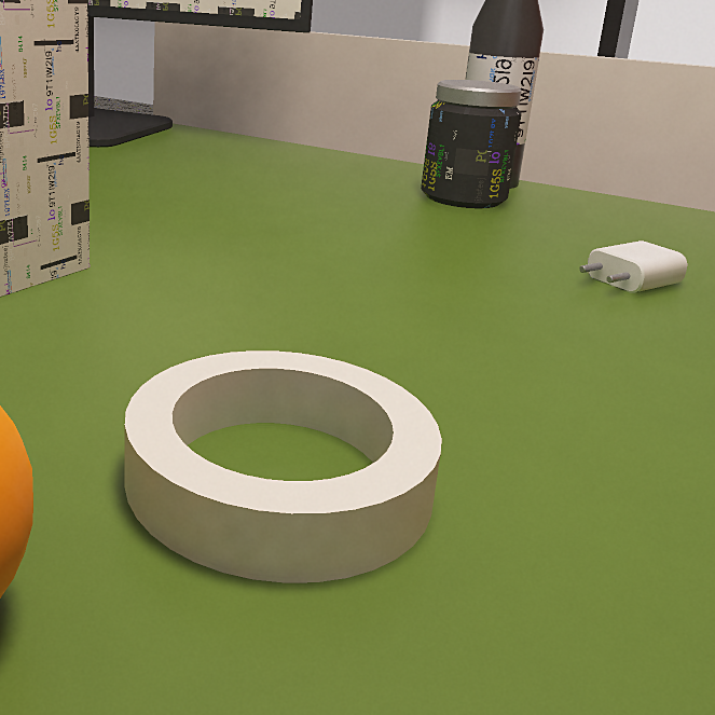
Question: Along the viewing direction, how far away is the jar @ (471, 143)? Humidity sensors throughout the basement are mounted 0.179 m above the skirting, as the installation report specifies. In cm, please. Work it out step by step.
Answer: Actual size ≈ 6.9 cm
Opposite edges: (427, 138), (514, 149)
Size in pixels = √((514 - 427)² + (149 - 138)²) = 88 px
Focal length ≈ 820 px
Distance from the camera = focal length · actual size / size in pixels = 820 · 6.9 / 88 = 64.3 cm
